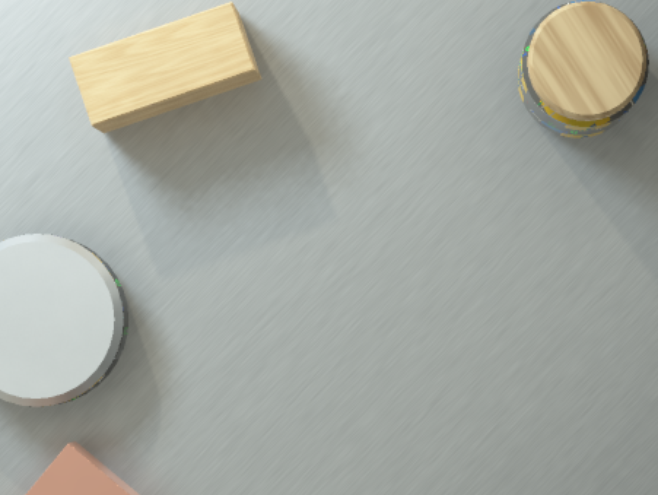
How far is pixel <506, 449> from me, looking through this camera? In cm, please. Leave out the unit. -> 156
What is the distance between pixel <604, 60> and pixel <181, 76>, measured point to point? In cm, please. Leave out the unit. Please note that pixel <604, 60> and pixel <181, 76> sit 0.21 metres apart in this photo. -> 21
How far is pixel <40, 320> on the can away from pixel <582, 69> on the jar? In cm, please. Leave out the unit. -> 30
